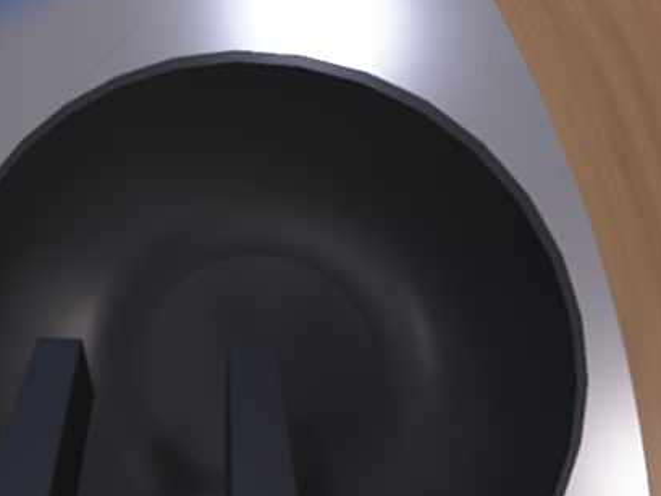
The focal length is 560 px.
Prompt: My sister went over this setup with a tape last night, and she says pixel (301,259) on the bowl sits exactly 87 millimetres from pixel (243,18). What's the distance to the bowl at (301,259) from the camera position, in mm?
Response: 183

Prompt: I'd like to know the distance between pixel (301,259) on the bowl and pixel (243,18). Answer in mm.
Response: 87

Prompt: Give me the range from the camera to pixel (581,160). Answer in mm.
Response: 183

